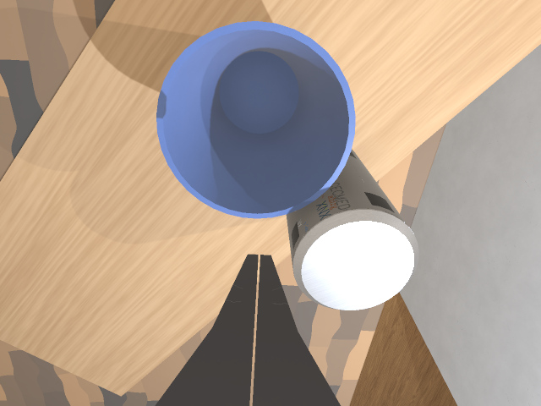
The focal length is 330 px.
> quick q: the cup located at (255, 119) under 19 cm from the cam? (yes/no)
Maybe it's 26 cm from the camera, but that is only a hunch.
No.
